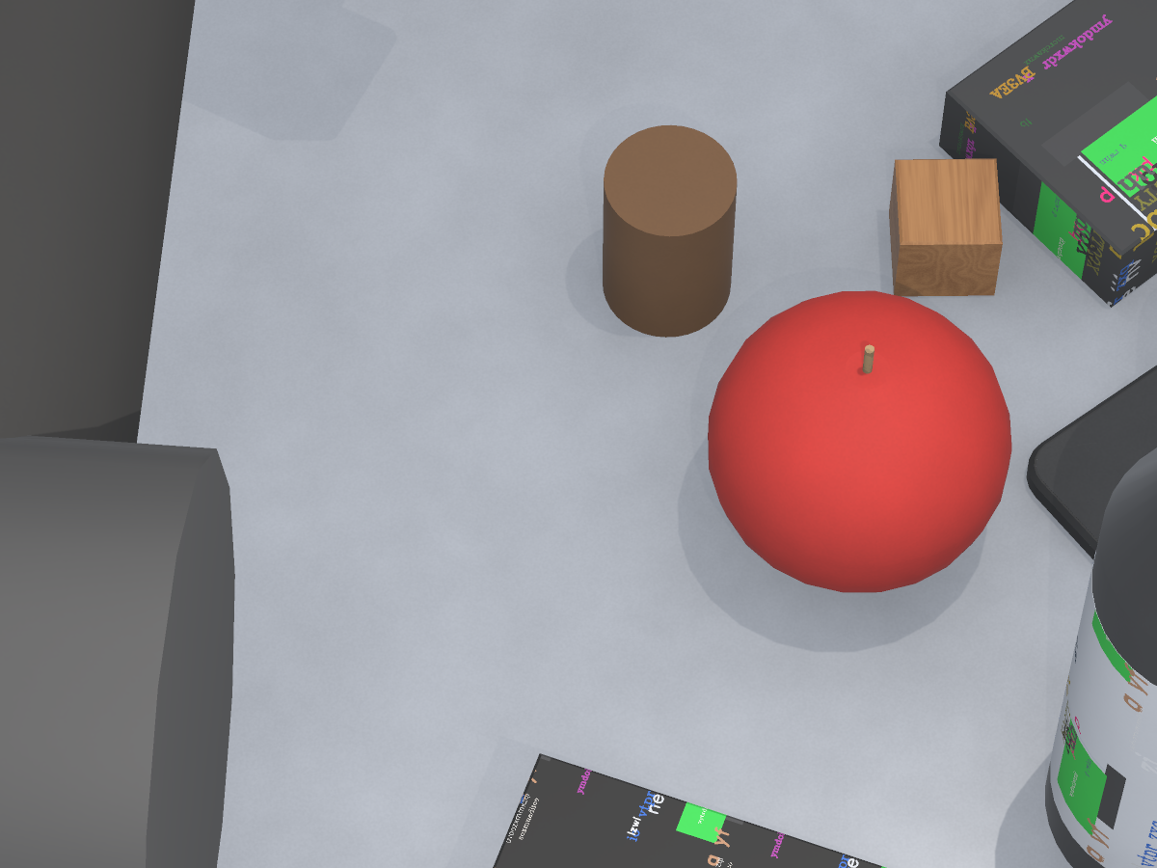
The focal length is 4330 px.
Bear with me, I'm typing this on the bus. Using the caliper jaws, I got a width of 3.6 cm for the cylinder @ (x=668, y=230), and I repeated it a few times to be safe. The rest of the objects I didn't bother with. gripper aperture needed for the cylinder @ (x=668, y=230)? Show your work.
Physical size ≈ 3.6 cm, as given
So the width is 3.6 cm.
